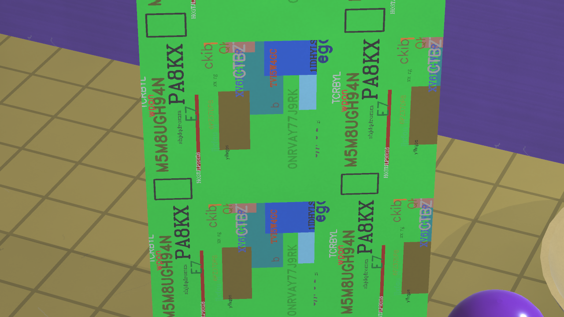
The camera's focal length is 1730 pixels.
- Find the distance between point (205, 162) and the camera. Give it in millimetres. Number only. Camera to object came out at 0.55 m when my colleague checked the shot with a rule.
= 550
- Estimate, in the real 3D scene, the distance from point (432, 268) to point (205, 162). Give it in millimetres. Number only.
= 178
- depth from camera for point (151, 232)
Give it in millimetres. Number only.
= 564
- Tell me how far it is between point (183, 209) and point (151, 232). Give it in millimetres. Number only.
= 14
